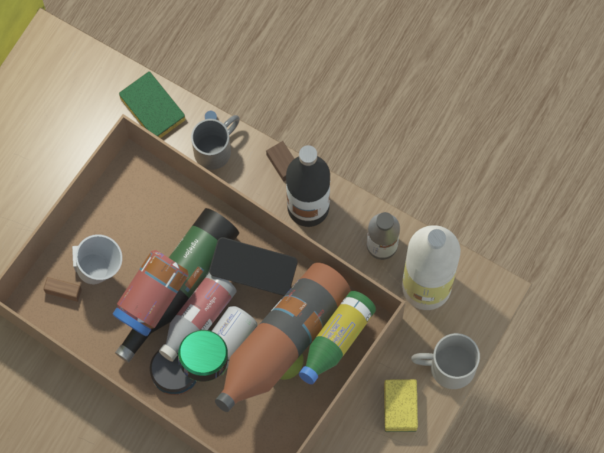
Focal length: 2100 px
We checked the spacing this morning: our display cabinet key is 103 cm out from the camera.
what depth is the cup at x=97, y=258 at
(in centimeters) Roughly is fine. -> 370
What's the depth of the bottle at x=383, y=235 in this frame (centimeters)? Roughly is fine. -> 363
